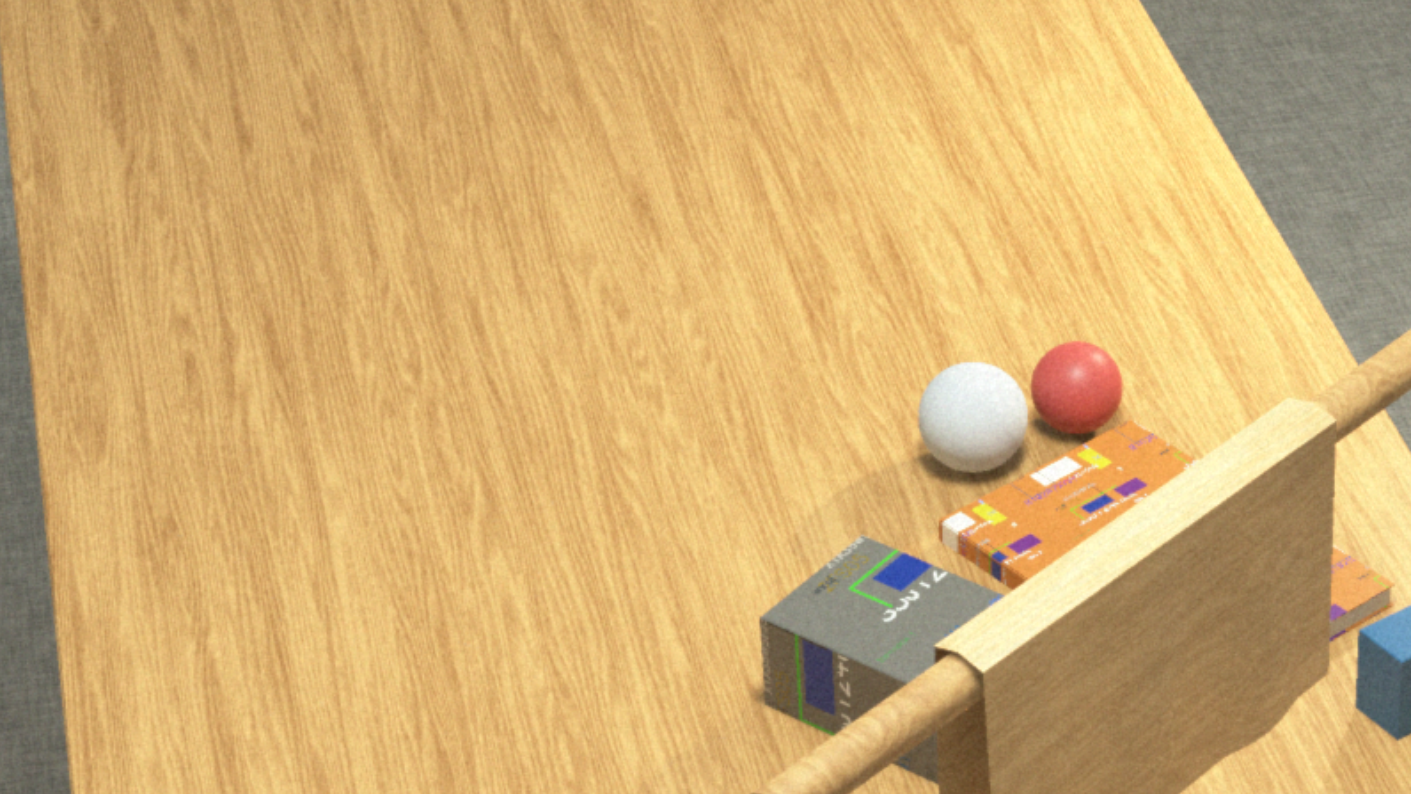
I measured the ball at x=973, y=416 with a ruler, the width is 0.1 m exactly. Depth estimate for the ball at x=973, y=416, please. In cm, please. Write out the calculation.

True size ≈ 10.0 cm (given)
Endpoints: (918, 417), (1026, 417)
Size in the image = 1026 - 918 = 108 px
Focal length ≈ 3950 px
Depth = focal length · true size / size in the image = 3950 · 10.0 / 108 = 365.7 cm
